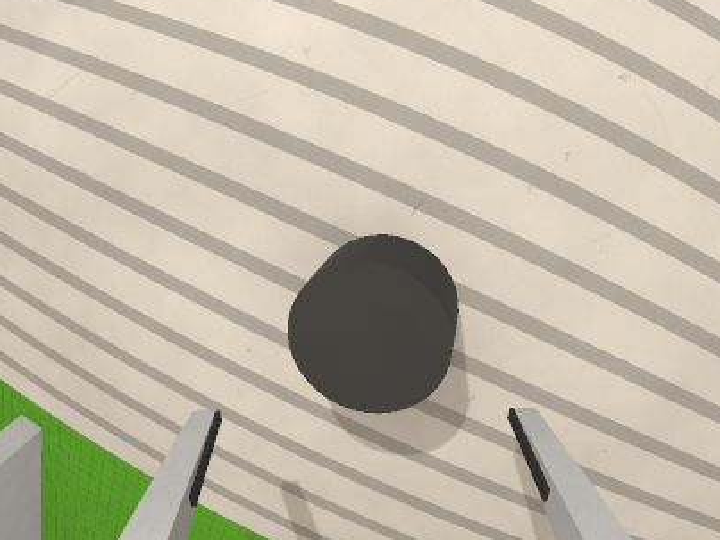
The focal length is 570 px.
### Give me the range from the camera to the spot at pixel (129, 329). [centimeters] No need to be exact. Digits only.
23

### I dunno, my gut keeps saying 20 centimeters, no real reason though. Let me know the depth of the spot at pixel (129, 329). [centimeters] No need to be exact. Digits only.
23

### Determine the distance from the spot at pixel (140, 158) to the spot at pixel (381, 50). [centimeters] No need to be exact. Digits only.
10

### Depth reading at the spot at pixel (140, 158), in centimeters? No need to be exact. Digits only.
20

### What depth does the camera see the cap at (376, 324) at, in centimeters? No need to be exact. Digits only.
17

